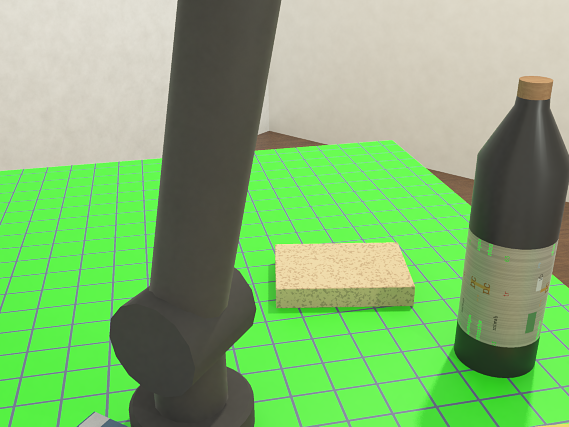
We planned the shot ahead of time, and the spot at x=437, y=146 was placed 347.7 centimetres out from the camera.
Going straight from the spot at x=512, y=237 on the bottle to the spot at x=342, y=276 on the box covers 26.2 centimetres.
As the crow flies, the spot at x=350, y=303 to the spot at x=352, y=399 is 17.3 centimetres.
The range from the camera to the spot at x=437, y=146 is 347.7 centimetres.
